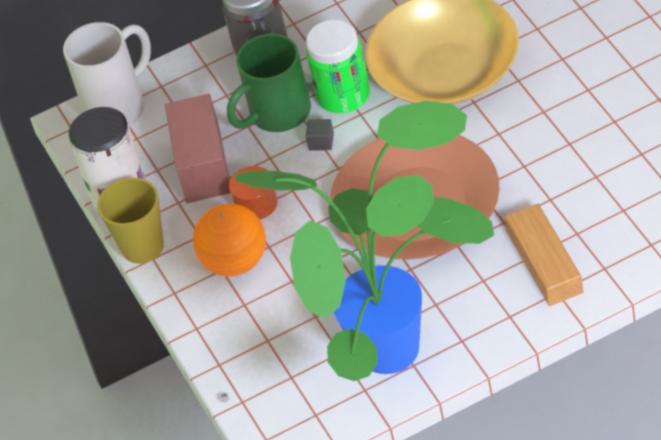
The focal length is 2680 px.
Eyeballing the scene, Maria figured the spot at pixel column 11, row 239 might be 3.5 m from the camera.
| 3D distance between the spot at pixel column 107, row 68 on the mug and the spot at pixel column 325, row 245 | 0.5 m |
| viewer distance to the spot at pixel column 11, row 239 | 4 m |
